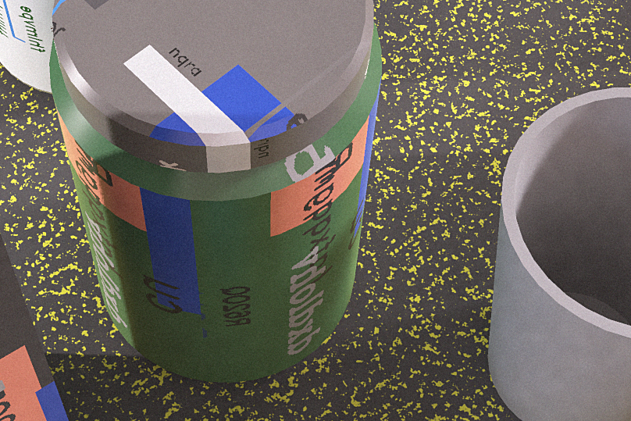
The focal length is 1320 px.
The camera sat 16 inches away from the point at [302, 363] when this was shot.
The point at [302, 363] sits 16 inches from the camera.
